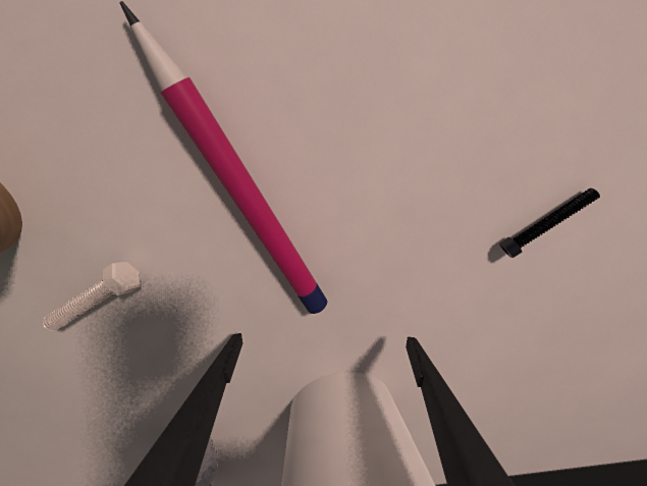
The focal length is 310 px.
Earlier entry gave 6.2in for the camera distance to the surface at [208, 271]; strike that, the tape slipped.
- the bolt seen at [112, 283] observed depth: 4.9in
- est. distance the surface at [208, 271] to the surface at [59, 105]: 3.1in
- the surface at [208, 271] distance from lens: 5.6in
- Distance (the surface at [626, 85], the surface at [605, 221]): 2.5in
